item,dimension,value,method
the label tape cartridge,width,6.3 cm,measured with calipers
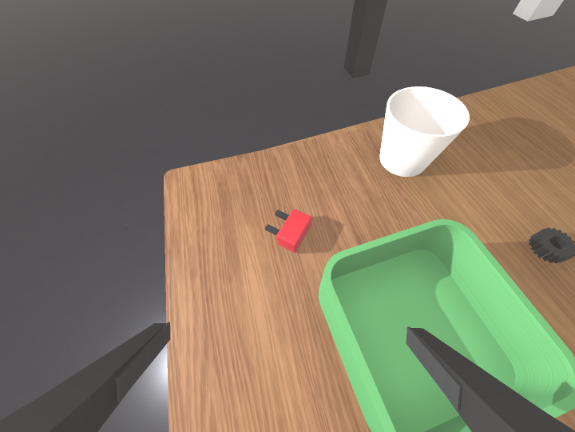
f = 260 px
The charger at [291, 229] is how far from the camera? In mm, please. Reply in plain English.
The camera is 276 millimeters from the charger at [291, 229].
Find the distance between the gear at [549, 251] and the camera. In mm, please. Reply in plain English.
The depth is 264 millimeters.
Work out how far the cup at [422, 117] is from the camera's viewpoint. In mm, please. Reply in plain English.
Estimated at 331 millimeters.
